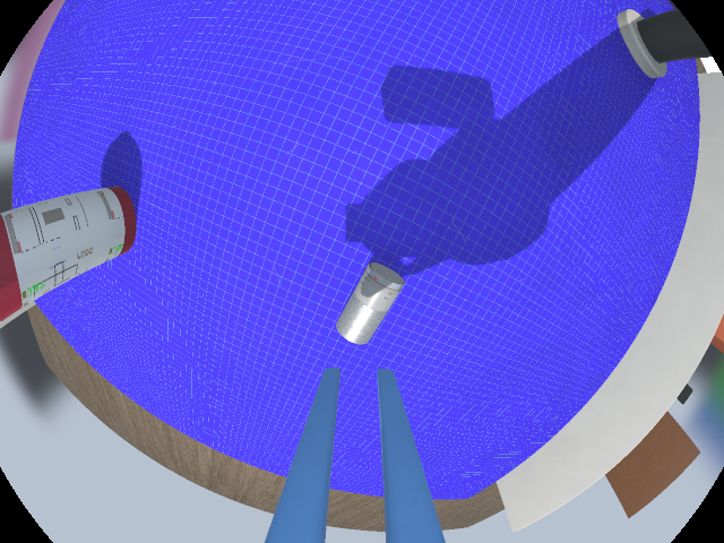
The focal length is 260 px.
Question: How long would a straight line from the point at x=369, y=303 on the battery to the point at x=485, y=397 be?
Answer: 17.9 centimetres

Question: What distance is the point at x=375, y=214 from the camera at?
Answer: 16.2 centimetres

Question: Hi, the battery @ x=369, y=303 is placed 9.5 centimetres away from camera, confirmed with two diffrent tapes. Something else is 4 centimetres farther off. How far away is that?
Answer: 13.5 centimetres

